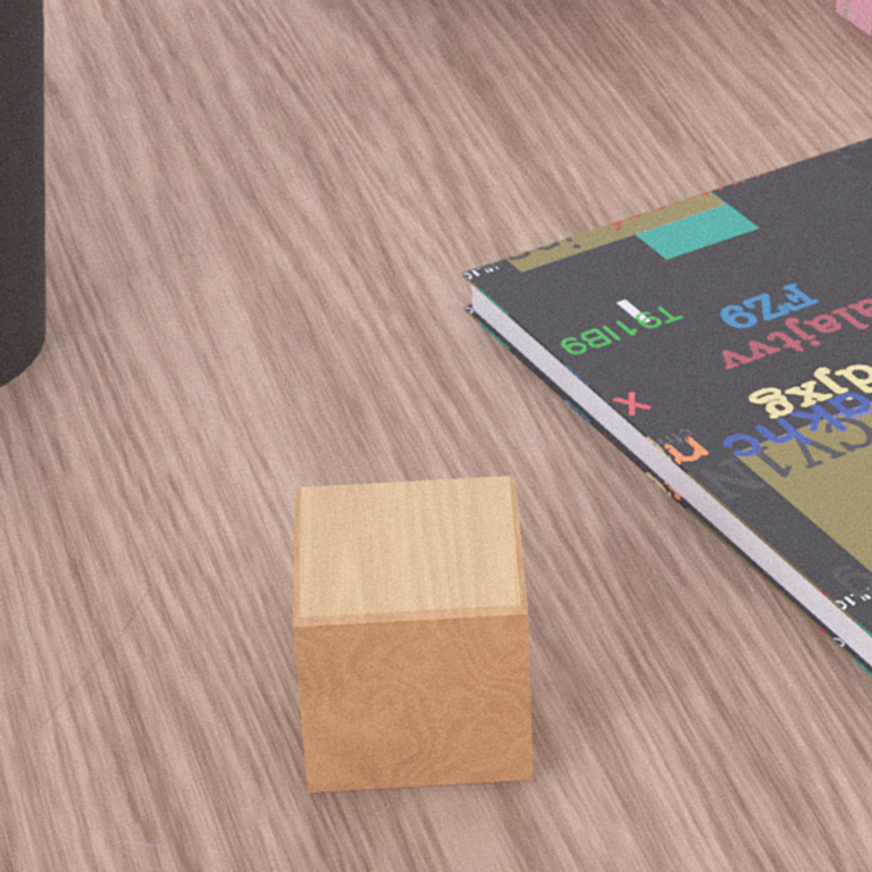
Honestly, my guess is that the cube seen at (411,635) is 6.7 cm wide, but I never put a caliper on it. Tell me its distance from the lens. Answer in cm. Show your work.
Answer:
True span ~ 4.4 cm
Edges: (295, 641), (528, 627)
Span in the image = sqrt((528 - 295)**2 + (641 - 627)**2) = 233 px
Focal length ~ 2810 px
Depth = focal length * true span / span in the image = 2810 * 4.4 / 233 = 53.1 cm
